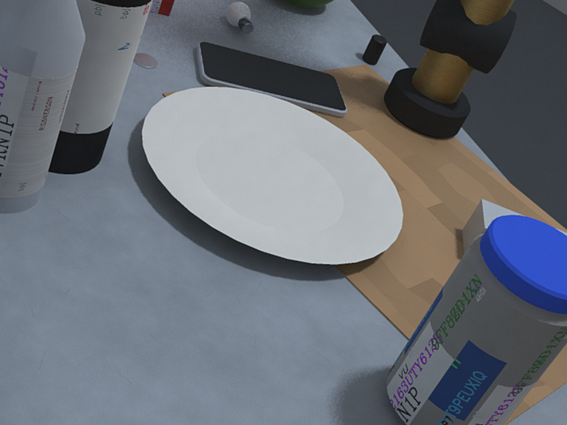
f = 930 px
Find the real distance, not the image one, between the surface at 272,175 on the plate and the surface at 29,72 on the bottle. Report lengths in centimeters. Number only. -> 27.8
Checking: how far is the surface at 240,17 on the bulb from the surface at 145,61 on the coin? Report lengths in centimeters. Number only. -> 15.8
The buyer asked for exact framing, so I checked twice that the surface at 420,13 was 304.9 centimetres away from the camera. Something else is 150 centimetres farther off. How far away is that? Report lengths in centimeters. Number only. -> 454.9
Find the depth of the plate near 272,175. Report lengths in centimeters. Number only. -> 77.8
